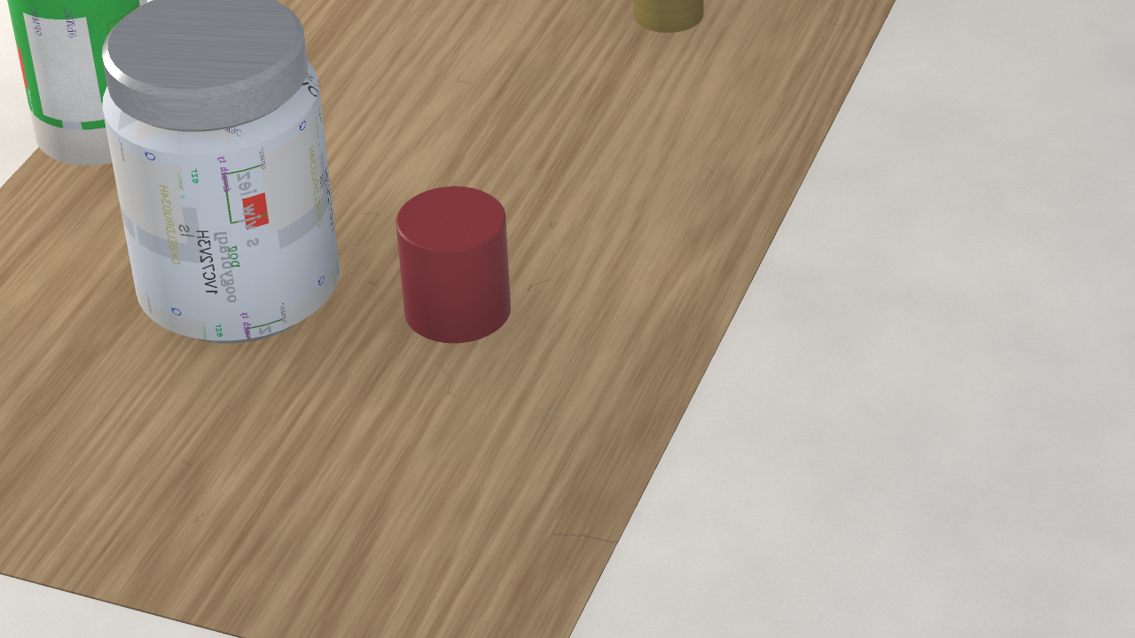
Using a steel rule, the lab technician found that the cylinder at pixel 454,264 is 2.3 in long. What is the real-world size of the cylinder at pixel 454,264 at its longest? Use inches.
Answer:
2.3 in.
